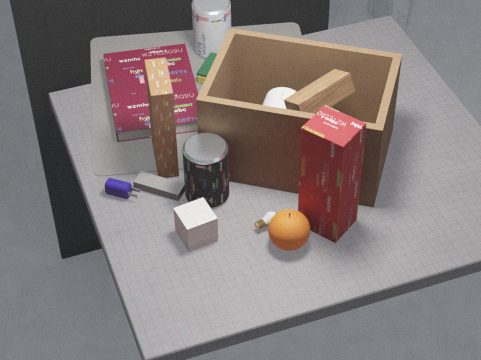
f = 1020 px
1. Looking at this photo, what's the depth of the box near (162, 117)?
1.65 m
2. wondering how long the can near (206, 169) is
0.11 m
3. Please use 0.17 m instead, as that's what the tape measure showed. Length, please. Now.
0.17 m
